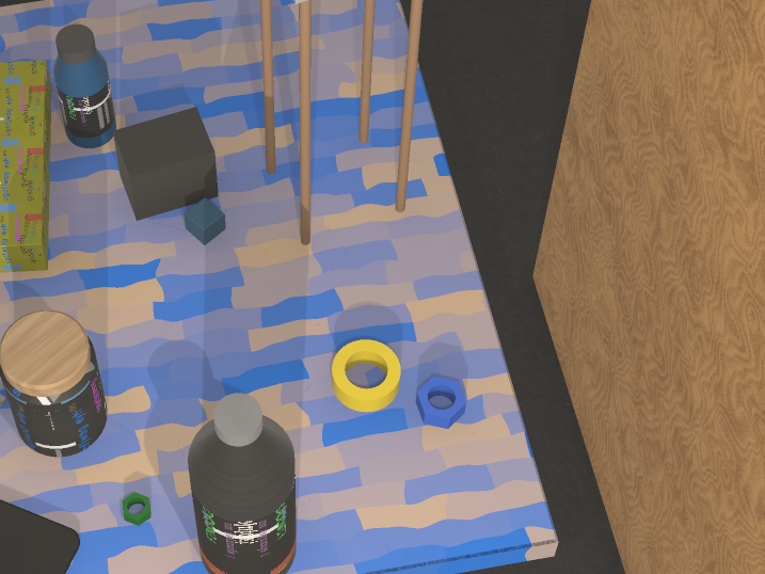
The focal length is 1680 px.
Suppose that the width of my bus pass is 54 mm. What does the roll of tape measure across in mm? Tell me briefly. Roughly 50 mm.
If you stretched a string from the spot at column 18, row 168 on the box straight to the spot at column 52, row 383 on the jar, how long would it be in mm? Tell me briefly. Straight line: 247 mm.
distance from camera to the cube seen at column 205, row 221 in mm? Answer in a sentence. It's about 1325 mm away.
